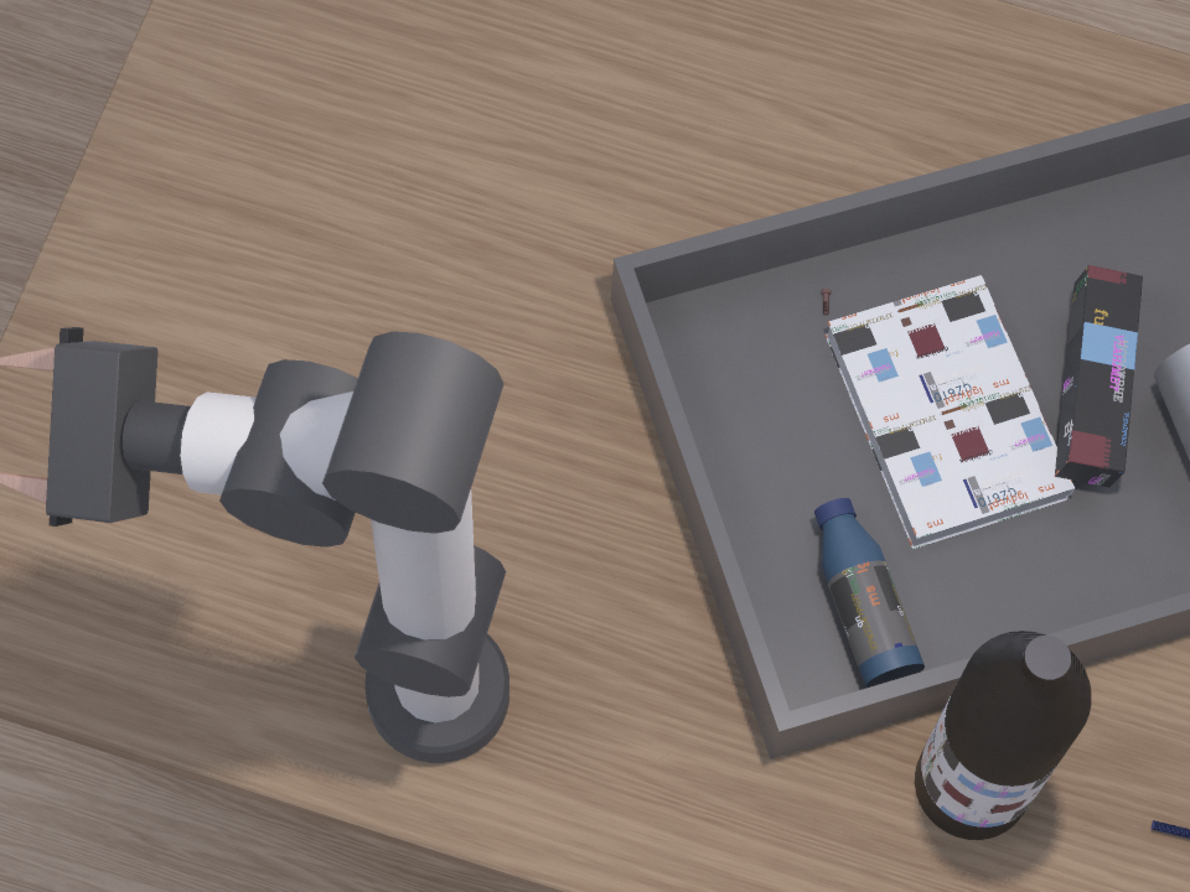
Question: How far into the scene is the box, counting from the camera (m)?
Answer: 2.07

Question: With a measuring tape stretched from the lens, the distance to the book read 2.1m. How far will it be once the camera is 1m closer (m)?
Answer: 1.1

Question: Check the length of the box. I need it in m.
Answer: 0.17

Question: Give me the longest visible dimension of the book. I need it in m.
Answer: 0.2

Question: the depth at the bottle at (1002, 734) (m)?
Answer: 1.78

